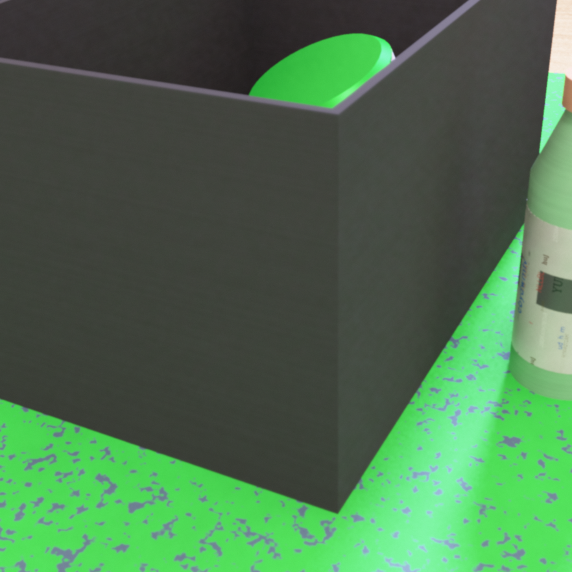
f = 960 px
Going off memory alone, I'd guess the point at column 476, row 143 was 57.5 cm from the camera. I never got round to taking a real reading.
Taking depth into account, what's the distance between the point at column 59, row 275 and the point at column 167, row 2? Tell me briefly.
Just about 21.7 cm.
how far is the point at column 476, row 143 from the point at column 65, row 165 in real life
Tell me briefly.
I get 19.8 cm.
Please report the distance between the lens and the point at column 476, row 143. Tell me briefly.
It's roughly 45.8 cm from the lens.
